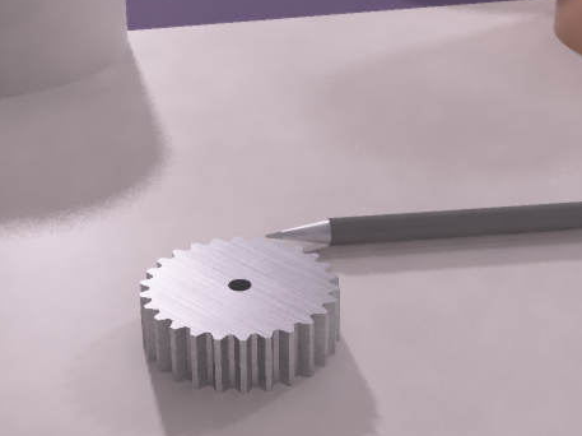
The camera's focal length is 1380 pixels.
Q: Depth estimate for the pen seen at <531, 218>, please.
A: around 15.2in
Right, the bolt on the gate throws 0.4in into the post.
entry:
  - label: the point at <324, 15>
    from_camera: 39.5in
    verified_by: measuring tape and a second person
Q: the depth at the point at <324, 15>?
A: 39.5in
